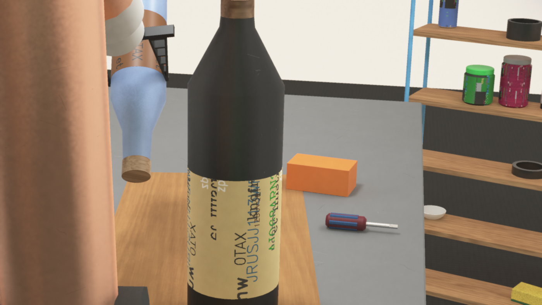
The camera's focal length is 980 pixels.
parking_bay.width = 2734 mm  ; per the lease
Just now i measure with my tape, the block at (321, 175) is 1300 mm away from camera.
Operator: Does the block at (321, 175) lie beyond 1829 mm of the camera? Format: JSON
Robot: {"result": false}
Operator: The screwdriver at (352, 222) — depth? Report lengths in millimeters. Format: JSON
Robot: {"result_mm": 1176}
